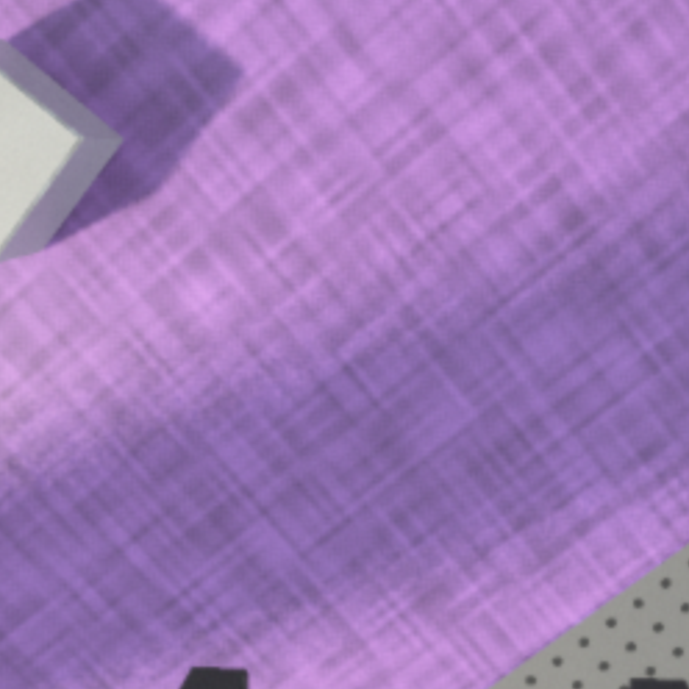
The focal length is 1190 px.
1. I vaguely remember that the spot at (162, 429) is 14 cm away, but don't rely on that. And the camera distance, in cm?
Depth: 30 cm.
